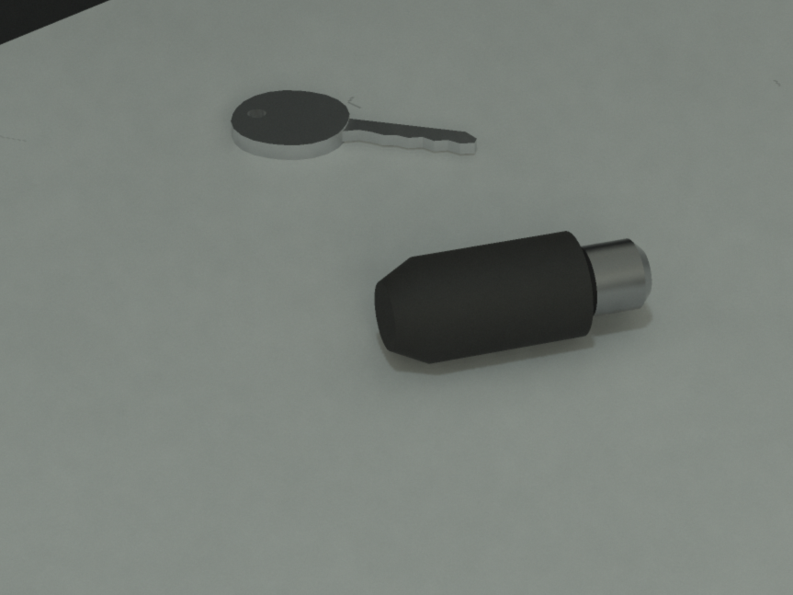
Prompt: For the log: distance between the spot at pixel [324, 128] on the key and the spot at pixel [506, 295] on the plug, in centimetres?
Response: 9.7 centimetres

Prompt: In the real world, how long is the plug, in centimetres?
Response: 5.3 centimetres

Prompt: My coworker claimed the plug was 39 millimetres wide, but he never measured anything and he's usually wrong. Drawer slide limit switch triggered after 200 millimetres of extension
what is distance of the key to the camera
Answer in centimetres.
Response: 64.7 centimetres

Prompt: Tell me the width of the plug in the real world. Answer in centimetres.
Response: 2 centimetres

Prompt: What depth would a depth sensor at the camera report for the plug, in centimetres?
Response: 56.4 centimetres

